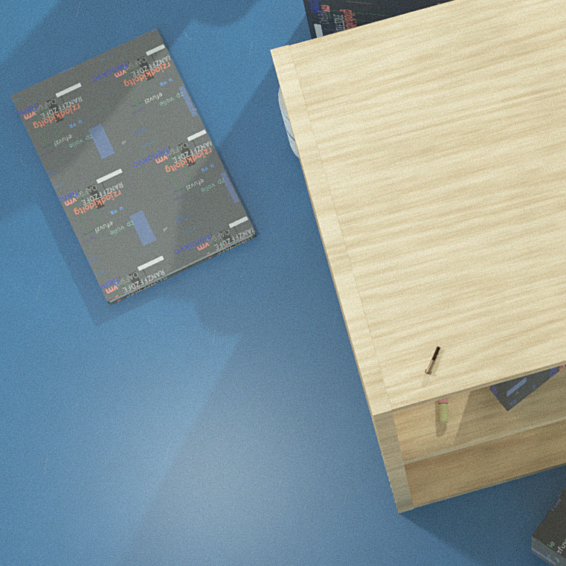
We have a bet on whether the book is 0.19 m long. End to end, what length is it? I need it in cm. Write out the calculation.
Depth ≈ 257.5 cm
Endpoints: (84, 61), (183, 271)
Apparent span = √((183 - 84)² + (271 - 61)²) = 232 px
Focal length ≈ 3090 px
Physical span = depth × apparent span / focal length = 257.5 × 232 / 3090 = 19.3 cm
